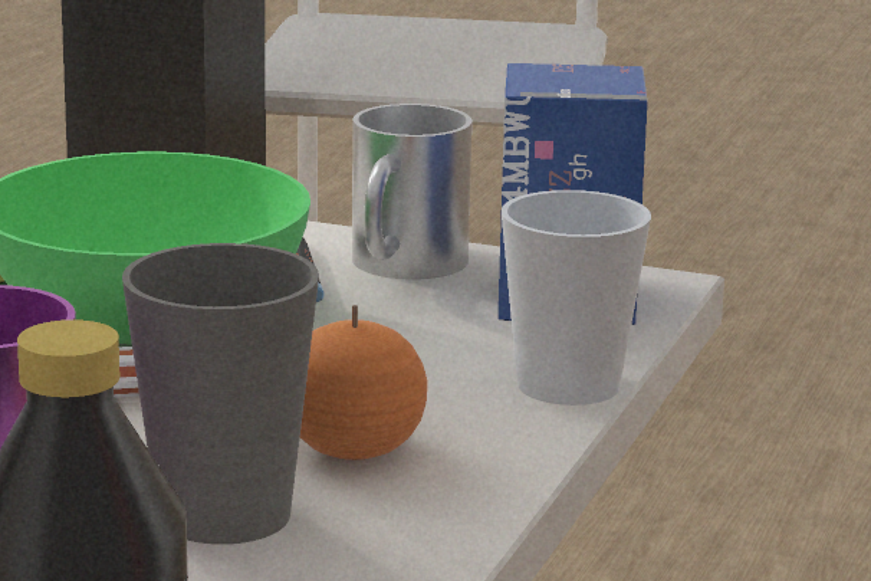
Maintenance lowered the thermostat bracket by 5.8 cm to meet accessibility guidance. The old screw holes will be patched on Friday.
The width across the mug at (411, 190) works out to 6.5 cm.
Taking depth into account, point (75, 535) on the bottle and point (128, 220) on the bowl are 63.8 cm apart.
